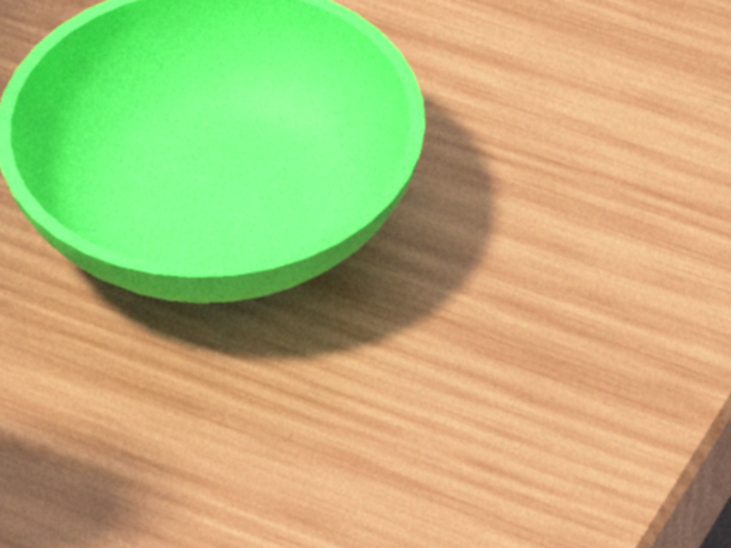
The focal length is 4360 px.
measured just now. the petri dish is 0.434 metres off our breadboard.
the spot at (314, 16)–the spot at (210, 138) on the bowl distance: 0.034 metres
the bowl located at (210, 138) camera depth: 0.92 metres
